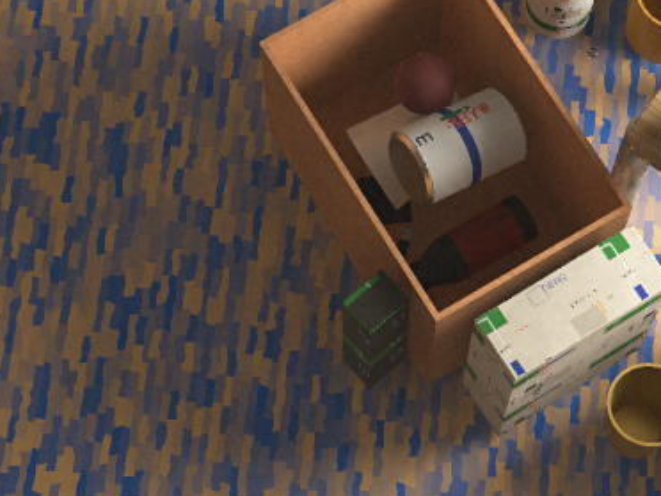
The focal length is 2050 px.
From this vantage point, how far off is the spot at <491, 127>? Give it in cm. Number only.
185
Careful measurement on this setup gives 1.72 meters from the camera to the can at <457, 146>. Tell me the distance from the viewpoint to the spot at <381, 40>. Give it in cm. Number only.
183
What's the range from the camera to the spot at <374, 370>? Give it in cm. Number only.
177
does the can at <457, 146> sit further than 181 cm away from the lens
no
